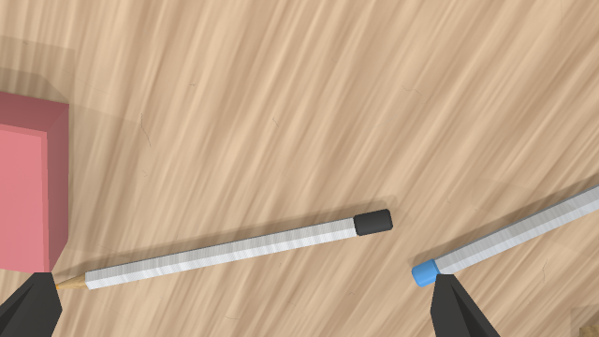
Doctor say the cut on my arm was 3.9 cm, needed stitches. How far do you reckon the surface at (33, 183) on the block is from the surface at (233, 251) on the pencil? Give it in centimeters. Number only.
7.8
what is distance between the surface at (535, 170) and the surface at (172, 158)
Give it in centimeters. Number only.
13.8
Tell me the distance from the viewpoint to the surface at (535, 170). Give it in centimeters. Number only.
21.7
